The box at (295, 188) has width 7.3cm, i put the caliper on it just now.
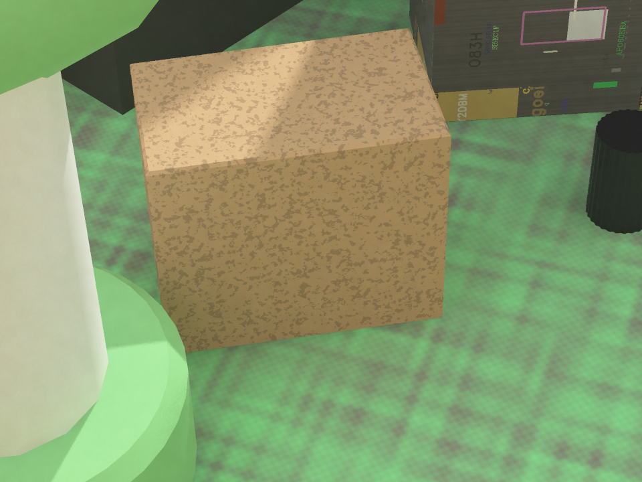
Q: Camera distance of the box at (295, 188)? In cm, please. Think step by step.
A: Actual size ≈ 7.3 cm (as stated)
Opposite edges: (148, 209), (449, 170)
Size in the image = √((449 − 148)² + (209 − 170)²) = 304 px
Focal length ≈ 1530 px
Distance from the camera = focal length × actual size / size in the image = 1530 × 7.3 / 304 = 36.7 cm
